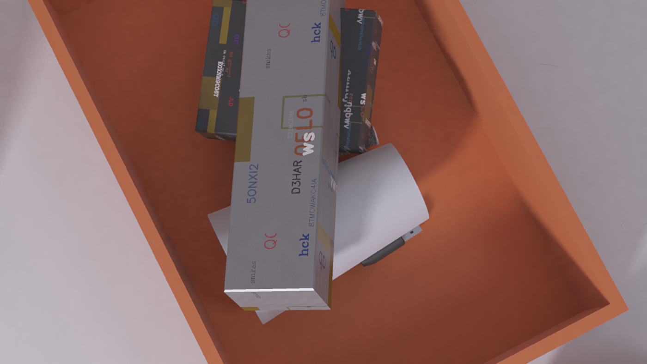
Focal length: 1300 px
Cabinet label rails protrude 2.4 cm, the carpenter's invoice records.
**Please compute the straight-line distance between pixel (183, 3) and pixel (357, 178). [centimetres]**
16

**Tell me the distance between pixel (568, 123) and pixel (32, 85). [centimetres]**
31

